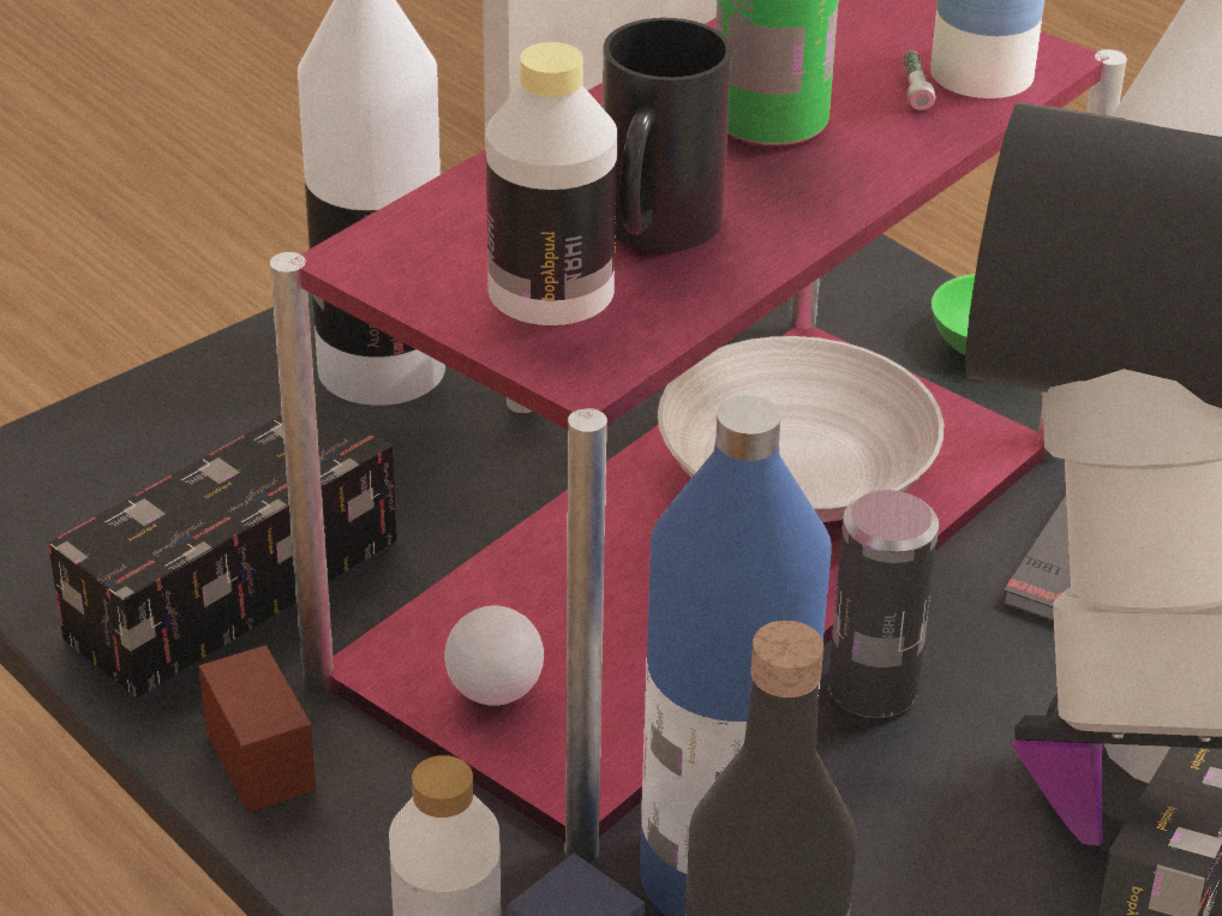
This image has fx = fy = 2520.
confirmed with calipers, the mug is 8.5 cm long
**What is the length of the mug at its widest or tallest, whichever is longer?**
8.5 cm

